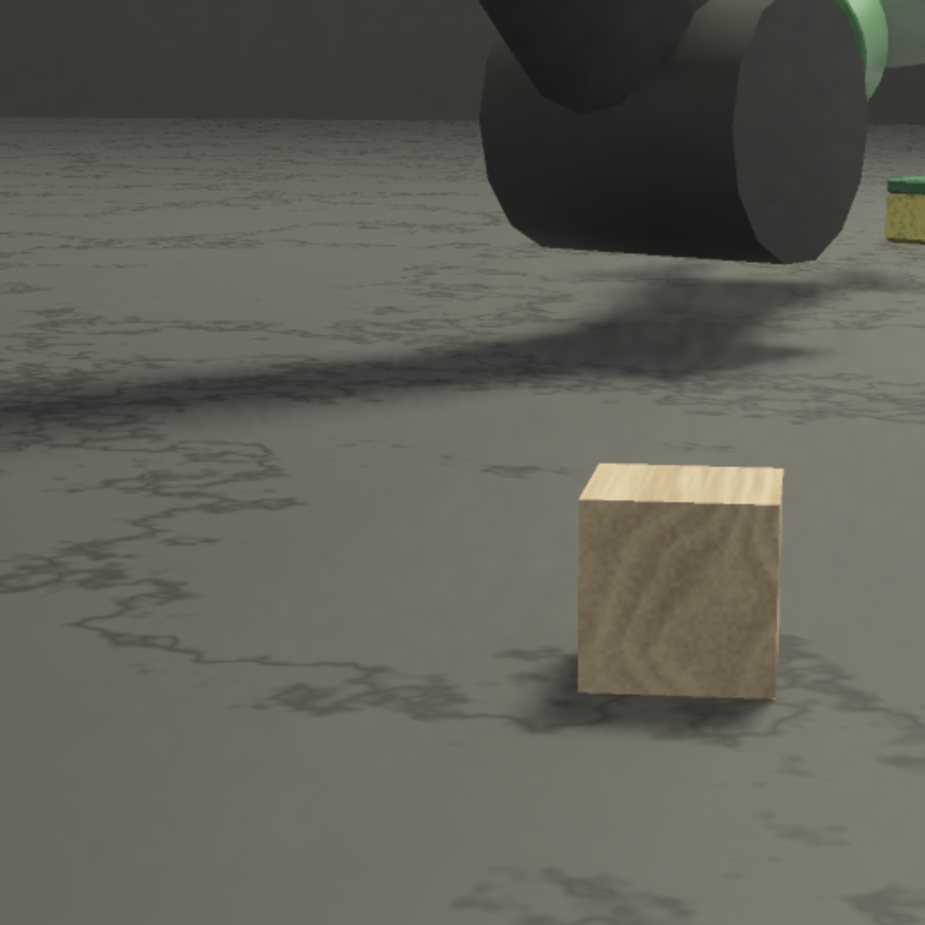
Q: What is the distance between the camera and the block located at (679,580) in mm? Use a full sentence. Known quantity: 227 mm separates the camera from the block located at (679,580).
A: In camera coordinates, the block located at (679,580) has a depth of 227 mm.
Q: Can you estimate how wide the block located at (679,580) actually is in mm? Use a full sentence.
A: In reality, the block located at (679,580) is 22 mm wide.
